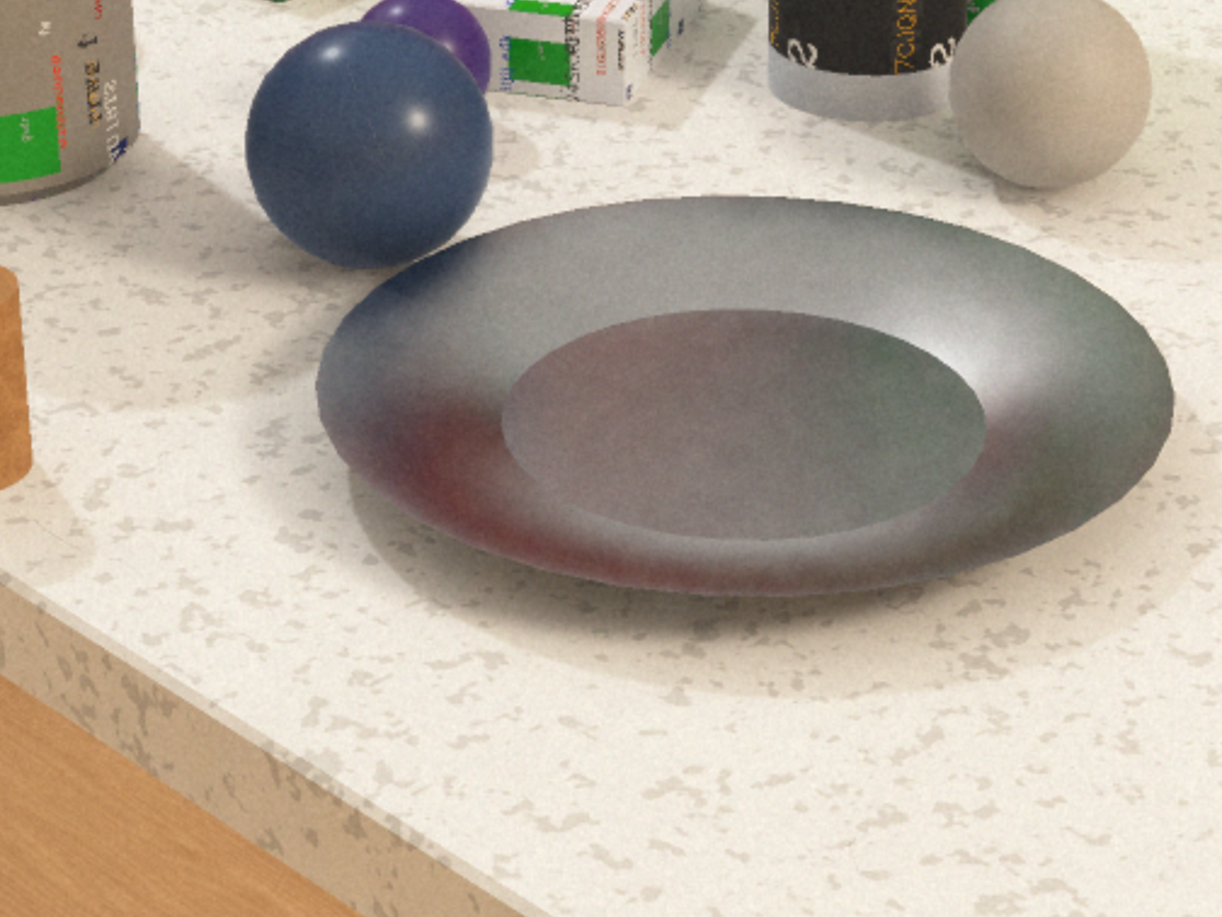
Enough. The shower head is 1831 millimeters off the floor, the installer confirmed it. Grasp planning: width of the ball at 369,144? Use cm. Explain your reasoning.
Depth ≈ 87.7 cm
Edge pixels: (281, 57), (456, 232)
Size in pixels = √((456 − 281)² + (232 − 57)²) = 247 px
Focal length ≈ 3330 px
Physical size = depth × size in pixels / focal length = 87.7 × 247 / 3330 = 6.5 cm
